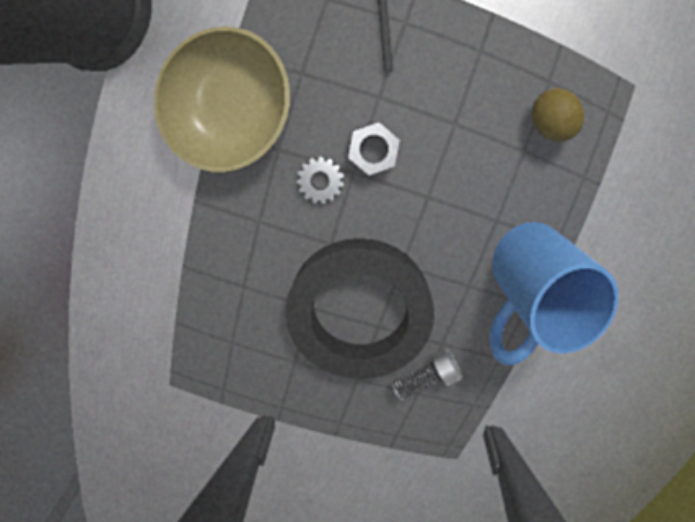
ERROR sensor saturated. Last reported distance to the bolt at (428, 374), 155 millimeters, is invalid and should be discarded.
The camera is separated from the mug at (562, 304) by 296 millimeters.
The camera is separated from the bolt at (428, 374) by 341 millimeters.
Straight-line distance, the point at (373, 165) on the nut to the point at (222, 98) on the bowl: 123 millimeters.
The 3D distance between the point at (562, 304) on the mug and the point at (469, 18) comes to 228 millimeters.
